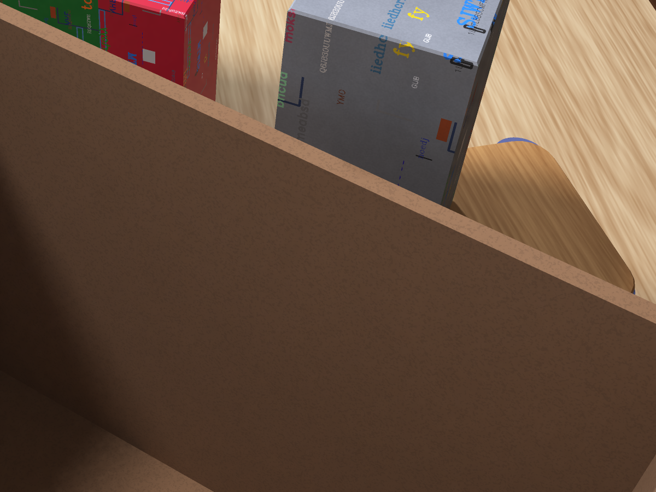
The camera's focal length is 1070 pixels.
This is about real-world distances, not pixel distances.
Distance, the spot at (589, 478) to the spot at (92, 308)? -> About 20.8 cm.
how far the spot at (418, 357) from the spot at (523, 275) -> Close to 6.1 cm.
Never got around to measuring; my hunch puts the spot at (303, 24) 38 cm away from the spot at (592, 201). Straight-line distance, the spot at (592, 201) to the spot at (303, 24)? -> Roughly 36.2 cm.
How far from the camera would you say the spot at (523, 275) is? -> Its depth is about 30.9 cm.
